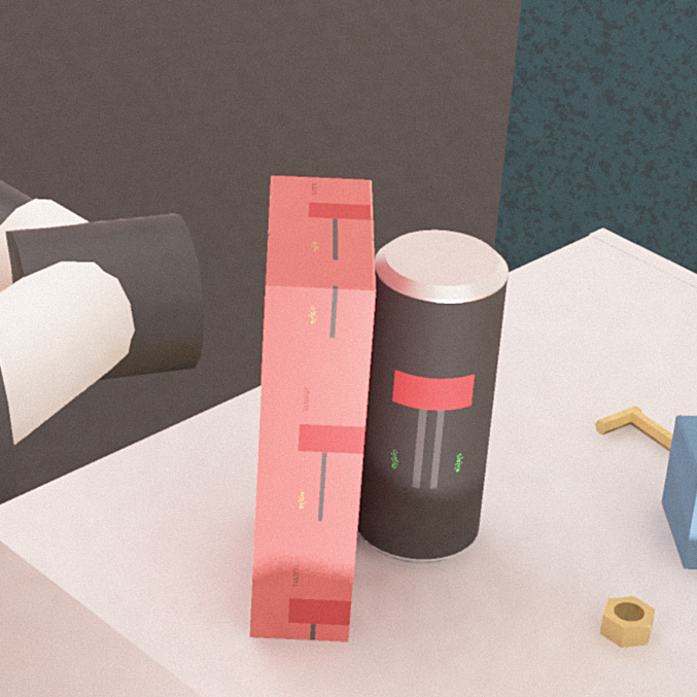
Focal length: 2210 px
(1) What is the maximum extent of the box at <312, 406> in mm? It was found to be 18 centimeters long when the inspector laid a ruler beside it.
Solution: 180 mm
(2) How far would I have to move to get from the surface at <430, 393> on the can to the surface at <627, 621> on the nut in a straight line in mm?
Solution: 119 mm
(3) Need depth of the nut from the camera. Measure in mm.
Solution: 870 mm
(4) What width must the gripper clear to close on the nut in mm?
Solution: 19 mm
